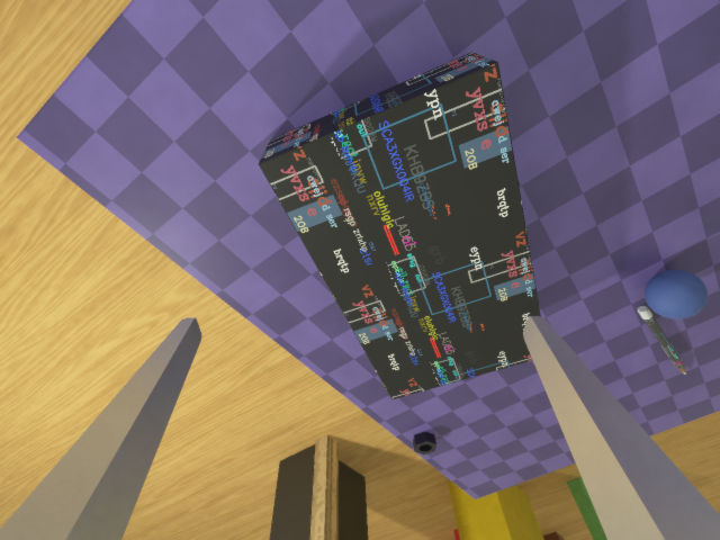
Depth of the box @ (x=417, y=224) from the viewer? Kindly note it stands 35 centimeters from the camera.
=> 35 centimeters
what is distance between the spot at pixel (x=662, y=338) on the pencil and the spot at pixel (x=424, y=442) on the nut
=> ~38 centimeters
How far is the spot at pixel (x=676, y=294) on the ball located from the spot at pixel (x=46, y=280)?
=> ~201 centimeters
